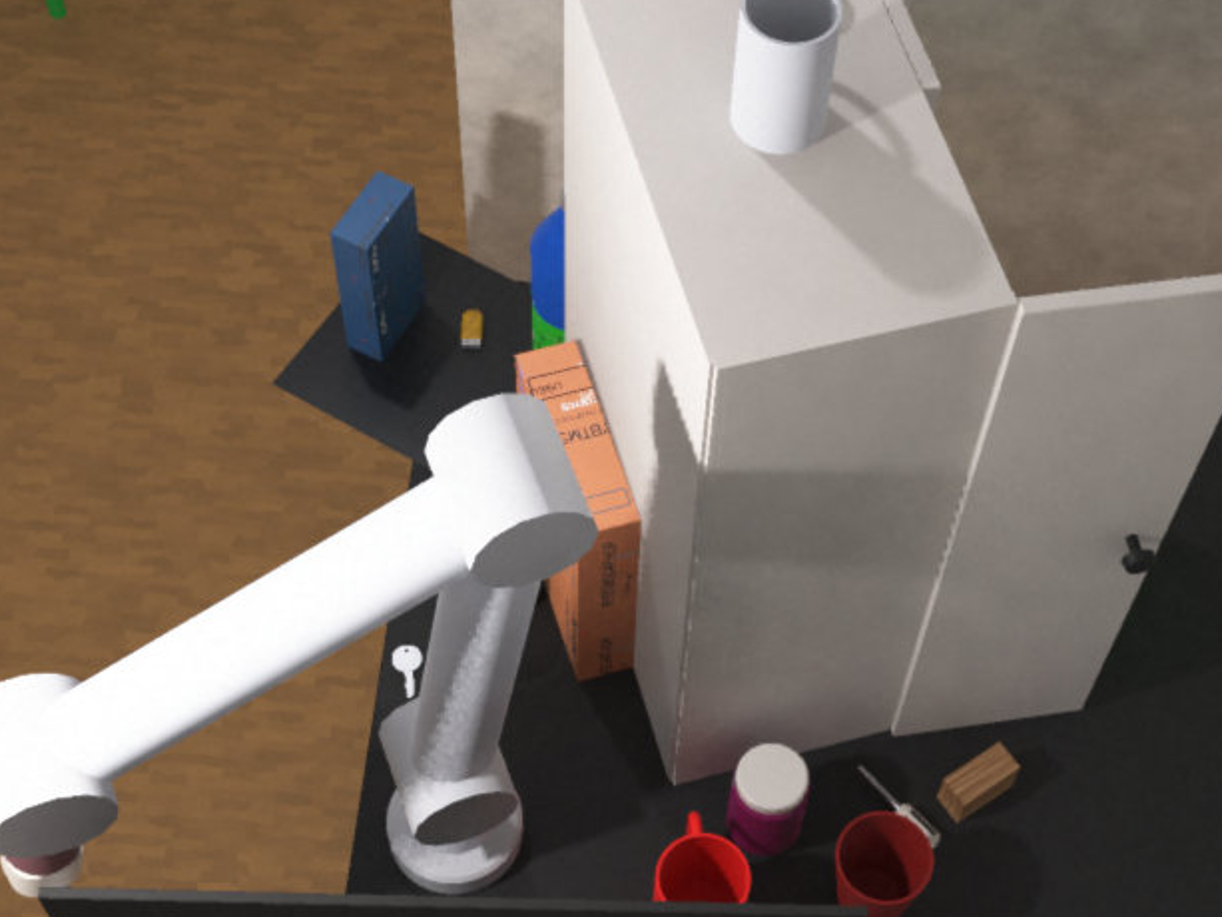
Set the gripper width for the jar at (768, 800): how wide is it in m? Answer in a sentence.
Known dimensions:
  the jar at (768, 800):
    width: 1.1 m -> Roughly 0.07 m. The 1.1 m figure must have the wrong number or unit.
